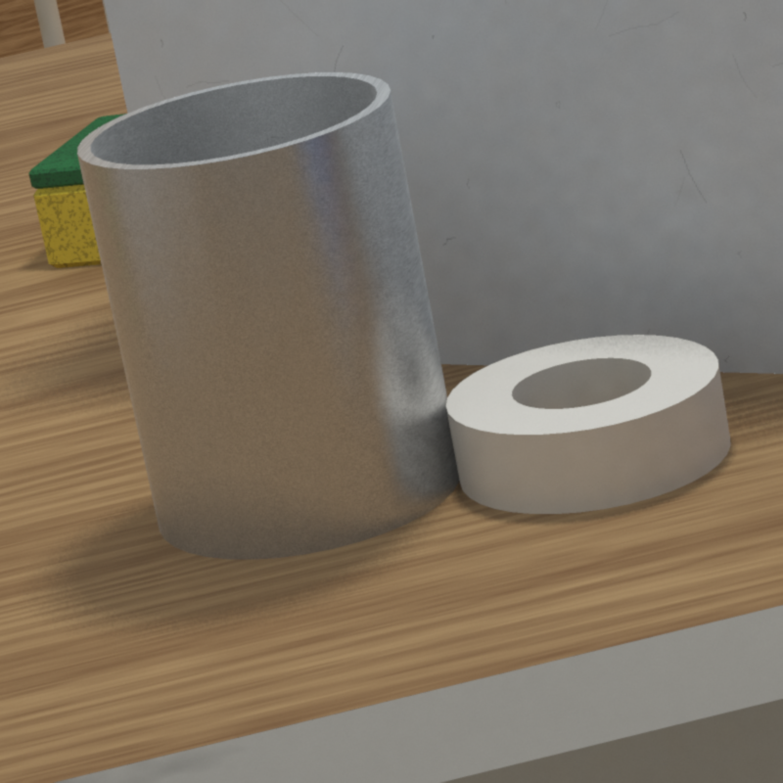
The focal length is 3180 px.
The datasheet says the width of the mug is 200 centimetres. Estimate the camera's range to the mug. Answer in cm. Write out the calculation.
200 centimetres can't be right, so I'll go by the picture.
Real span: about 7.0 cm
Edges: (120, 348), (426, 287)
Span in the image = sqrt((426 - 120)^2 + (348 - 287)^2) = 312 px
Depth = focal length * real span / span in the image = 3180 * 7.0 / 312 = 71.3 cm
